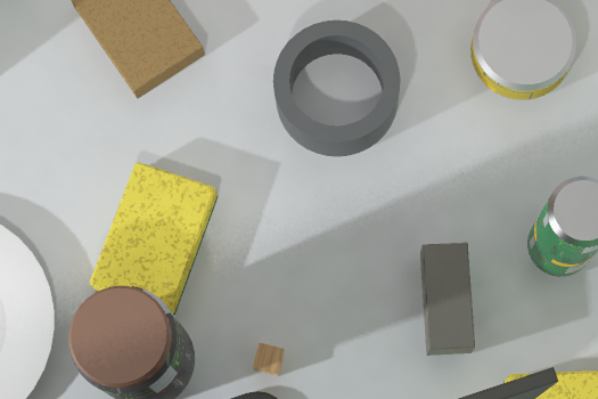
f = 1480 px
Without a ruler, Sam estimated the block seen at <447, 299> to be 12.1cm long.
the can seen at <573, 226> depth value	107.6cm.
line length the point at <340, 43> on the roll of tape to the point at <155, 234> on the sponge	21.6cm.
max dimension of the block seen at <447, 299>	8.5cm.
